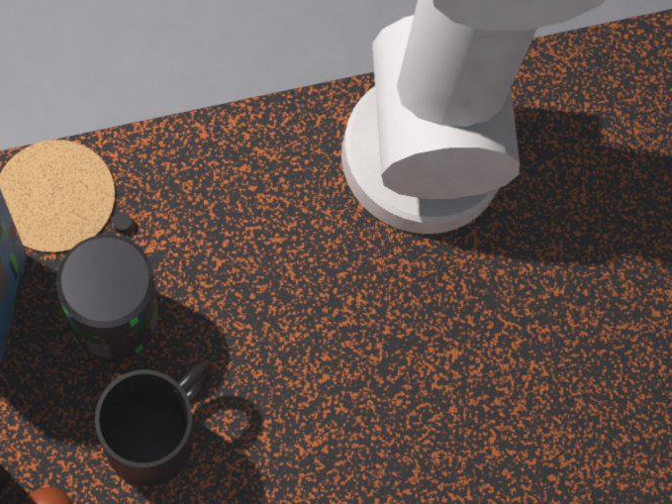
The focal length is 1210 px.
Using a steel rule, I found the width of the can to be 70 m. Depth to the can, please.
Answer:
909 mm.
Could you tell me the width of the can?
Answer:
It looks closer to 70 mm, so I'd double-check that 70 m.
